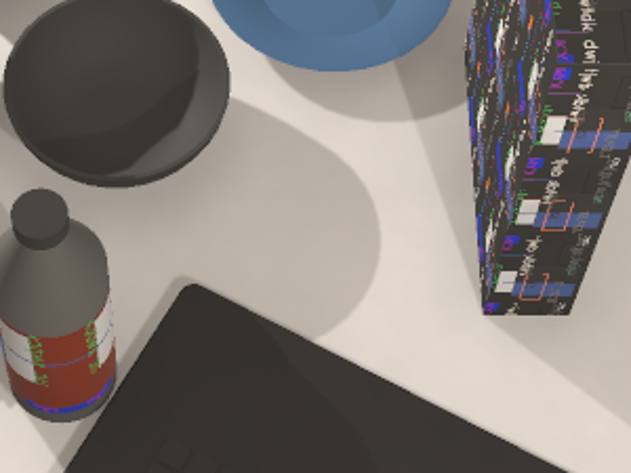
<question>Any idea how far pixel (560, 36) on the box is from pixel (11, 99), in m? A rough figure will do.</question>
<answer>0.41 meters.</answer>
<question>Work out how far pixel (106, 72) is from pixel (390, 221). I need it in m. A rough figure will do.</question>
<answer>0.22 meters.</answer>
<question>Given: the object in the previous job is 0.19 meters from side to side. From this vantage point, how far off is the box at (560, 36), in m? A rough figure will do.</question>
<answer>0.95 meters.</answer>
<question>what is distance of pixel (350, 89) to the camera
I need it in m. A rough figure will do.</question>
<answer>1.27 meters.</answer>
